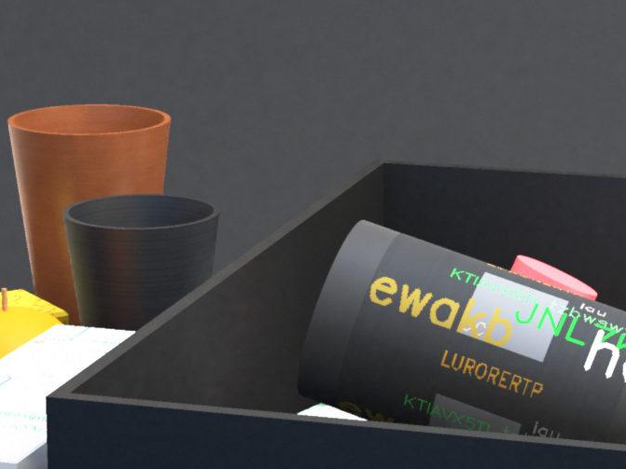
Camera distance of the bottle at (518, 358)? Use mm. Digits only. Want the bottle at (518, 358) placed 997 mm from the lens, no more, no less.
818

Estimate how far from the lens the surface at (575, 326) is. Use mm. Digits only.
824

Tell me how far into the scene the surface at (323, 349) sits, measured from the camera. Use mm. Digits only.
834

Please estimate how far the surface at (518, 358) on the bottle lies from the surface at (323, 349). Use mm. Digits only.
69

